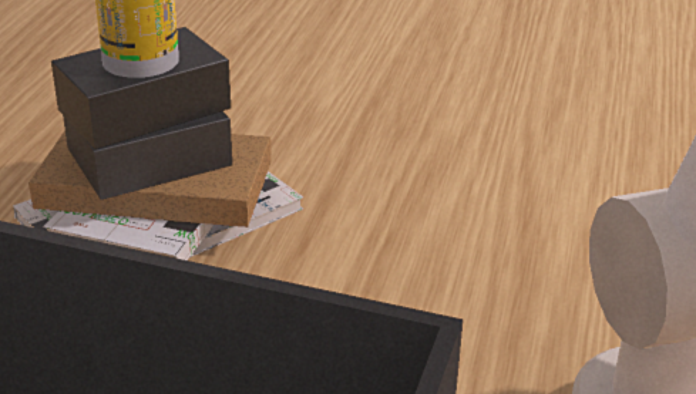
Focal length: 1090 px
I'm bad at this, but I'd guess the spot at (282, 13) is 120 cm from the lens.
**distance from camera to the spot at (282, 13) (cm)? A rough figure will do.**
~138 cm

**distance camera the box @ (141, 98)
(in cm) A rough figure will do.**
~89 cm

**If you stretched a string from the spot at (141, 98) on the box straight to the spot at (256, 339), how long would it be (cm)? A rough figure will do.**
~37 cm

